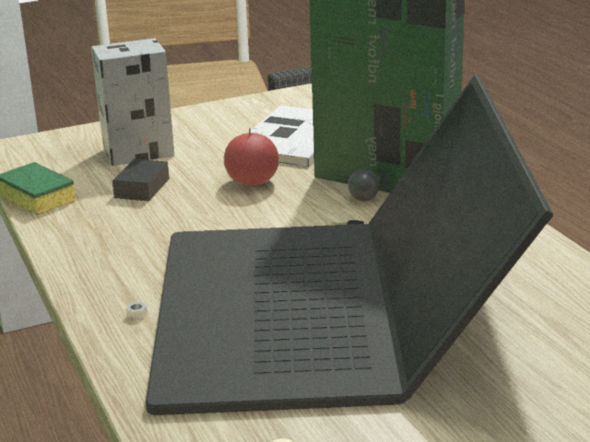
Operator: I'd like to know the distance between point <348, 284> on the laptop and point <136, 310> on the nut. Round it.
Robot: roughly 23 cm
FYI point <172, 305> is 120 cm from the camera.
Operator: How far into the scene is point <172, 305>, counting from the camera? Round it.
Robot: 120 cm, going by the figure you gave.
